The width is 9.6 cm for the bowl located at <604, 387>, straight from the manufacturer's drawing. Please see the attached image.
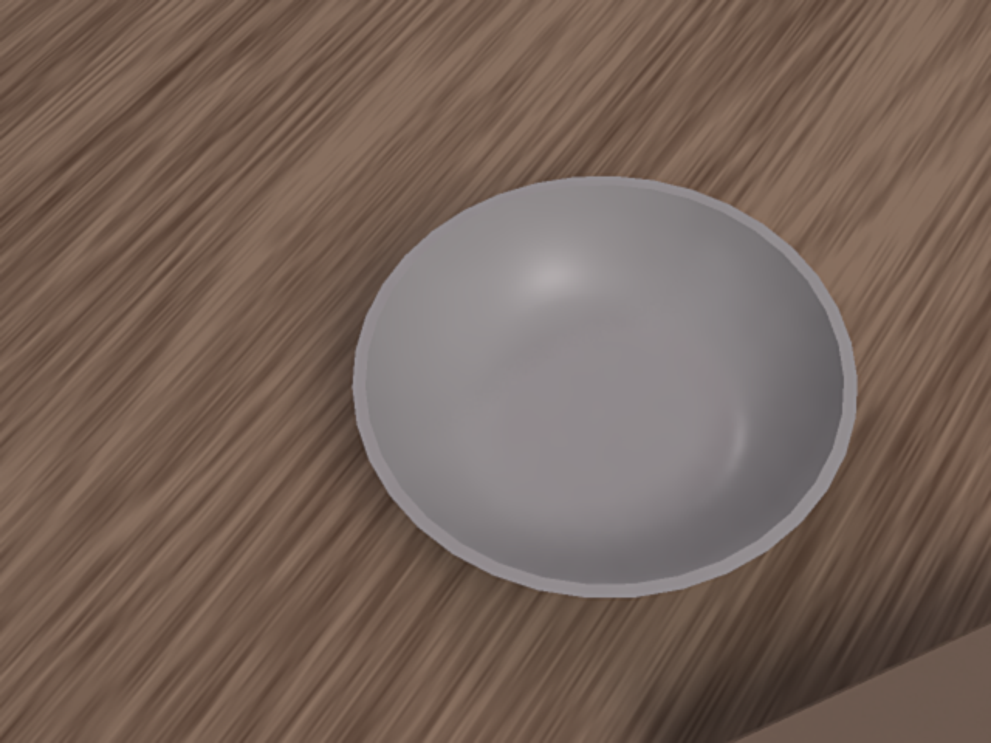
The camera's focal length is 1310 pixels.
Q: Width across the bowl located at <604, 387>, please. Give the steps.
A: True size ≈ 9.6 cm (given)
Answer: 9.6 cm
